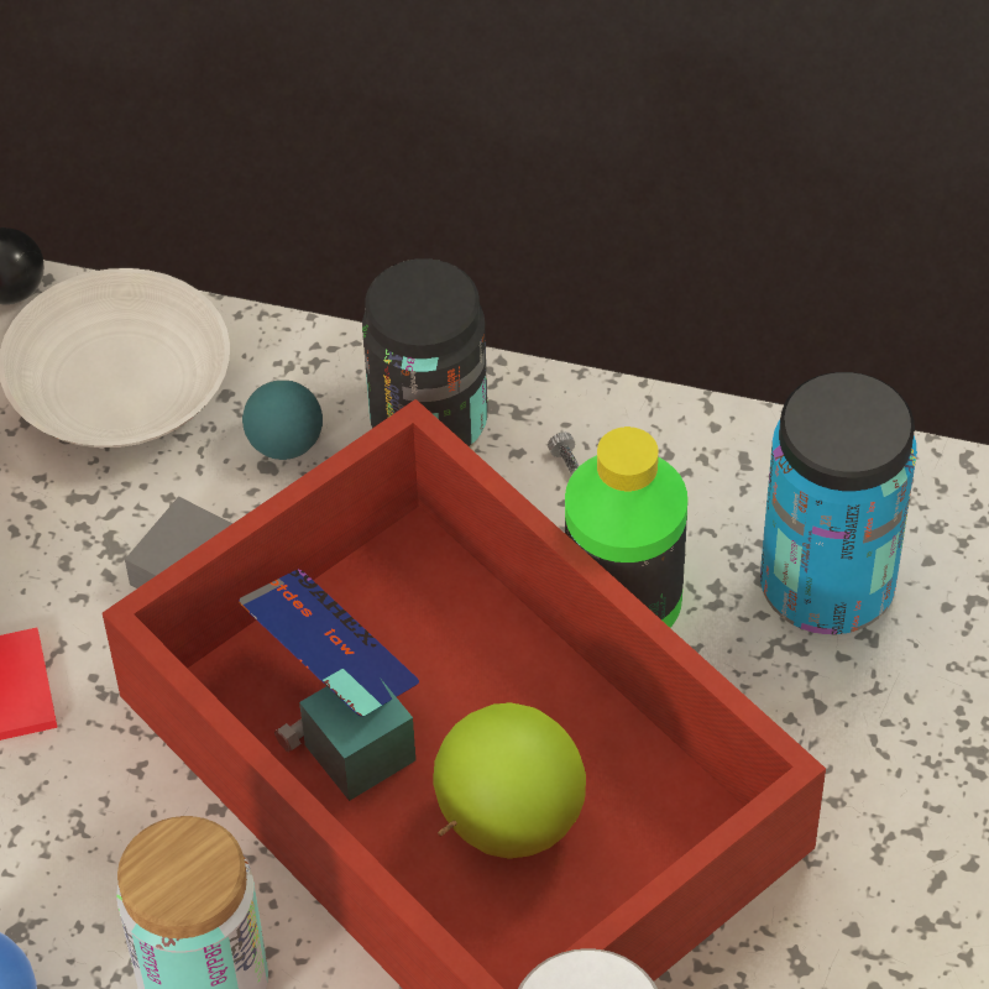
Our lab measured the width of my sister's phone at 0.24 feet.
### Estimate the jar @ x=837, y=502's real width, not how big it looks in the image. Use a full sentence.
The jar @ x=837, y=502 has a width of 0.2 feet.

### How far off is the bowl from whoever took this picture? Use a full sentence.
The depth of the bowl is 5.3 feet.

